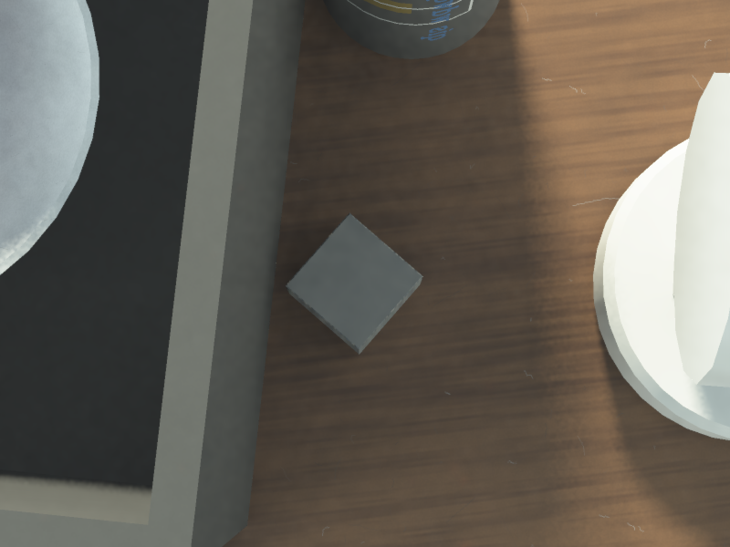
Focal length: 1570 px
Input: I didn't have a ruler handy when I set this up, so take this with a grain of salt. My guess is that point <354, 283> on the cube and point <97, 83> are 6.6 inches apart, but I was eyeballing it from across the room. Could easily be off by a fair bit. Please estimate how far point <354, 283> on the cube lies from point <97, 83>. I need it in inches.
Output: 5
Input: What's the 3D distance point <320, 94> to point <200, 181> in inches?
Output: 9.2
